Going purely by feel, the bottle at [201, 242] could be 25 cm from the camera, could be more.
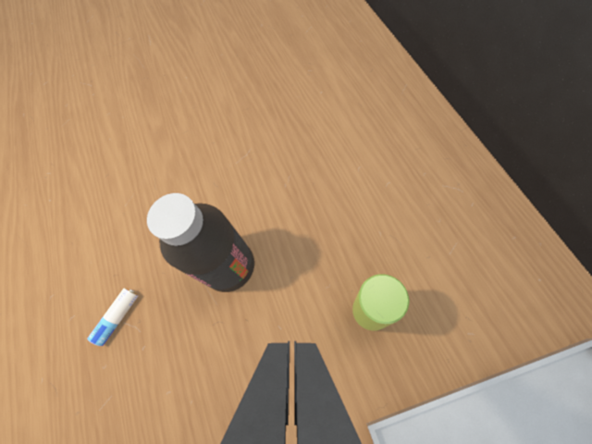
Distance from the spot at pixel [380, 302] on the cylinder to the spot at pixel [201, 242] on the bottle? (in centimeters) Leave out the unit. 12.4
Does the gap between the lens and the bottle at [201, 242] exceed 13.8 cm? Yes
